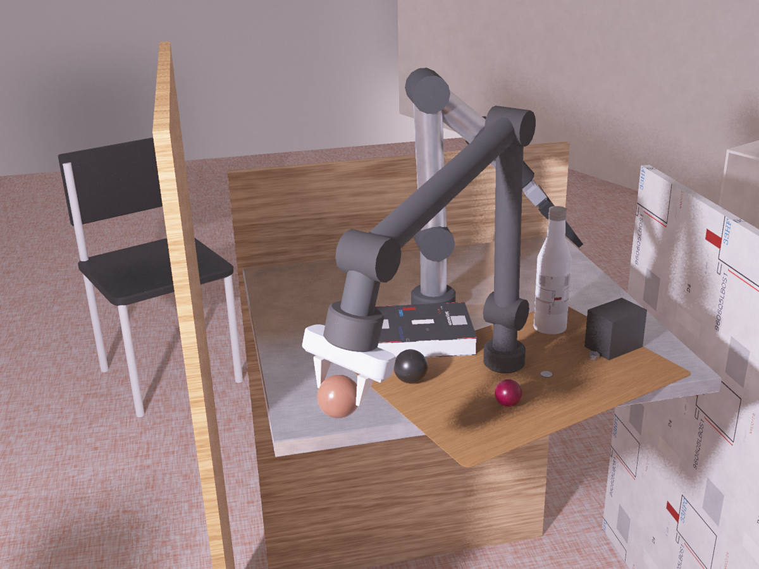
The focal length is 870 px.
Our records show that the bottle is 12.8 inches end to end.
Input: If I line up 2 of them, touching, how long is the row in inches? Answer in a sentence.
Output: That comes to 25.6 inches.
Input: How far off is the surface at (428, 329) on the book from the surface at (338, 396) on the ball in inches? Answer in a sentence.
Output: The Euclidean distance from the surface at (338, 396) on the ball to the surface at (428, 329) on the book measures 27.1 inches.
